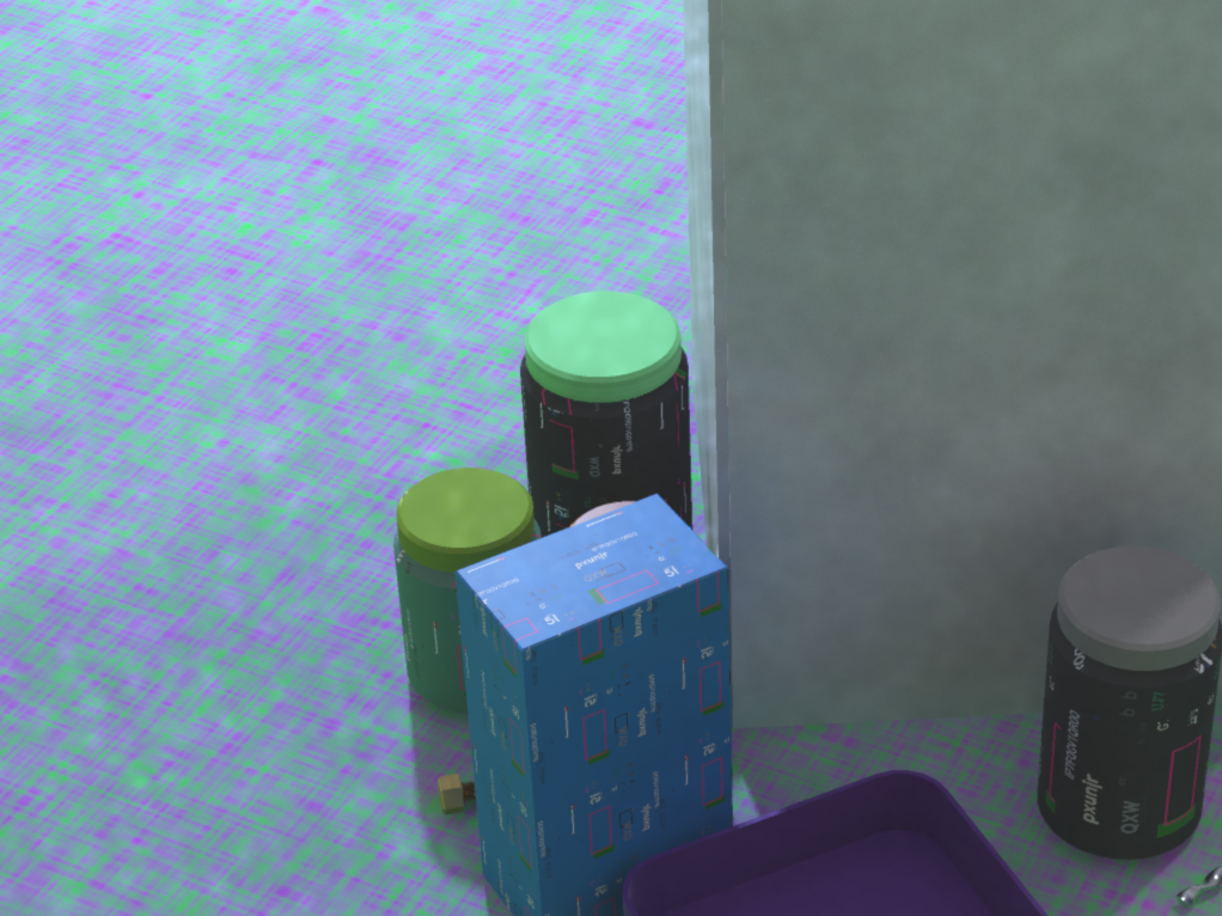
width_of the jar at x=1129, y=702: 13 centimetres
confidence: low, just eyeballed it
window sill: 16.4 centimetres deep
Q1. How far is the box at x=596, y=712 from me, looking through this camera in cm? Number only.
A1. 118.4

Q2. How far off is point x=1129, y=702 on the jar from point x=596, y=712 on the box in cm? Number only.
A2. 22.7

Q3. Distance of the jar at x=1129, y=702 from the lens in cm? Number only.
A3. 122.9

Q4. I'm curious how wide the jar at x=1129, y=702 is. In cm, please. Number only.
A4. 7.3

